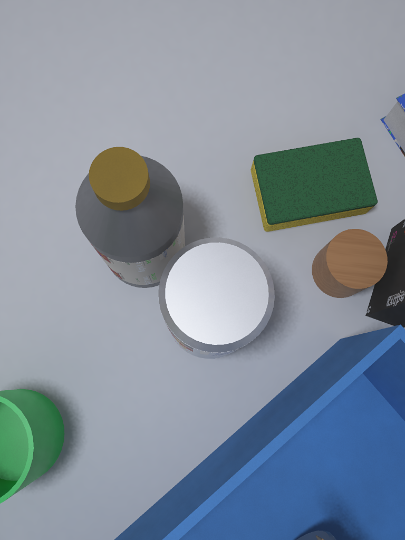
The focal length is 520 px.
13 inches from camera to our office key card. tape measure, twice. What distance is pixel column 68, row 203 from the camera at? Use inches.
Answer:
16.8
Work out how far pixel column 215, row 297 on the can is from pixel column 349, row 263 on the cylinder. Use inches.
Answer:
5.1
